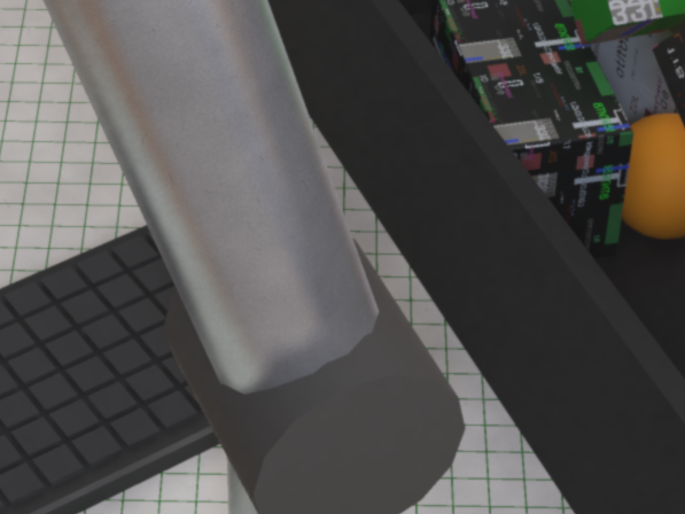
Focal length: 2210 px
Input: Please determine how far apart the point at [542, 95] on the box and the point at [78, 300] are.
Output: 233 millimeters
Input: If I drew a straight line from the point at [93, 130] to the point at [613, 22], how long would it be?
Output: 275 millimeters
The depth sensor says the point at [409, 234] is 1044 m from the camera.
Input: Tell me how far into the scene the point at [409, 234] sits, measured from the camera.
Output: About 1044 millimeters, going by the photo. Is 1044 m a typo?
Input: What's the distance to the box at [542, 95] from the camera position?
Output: 1023 millimeters
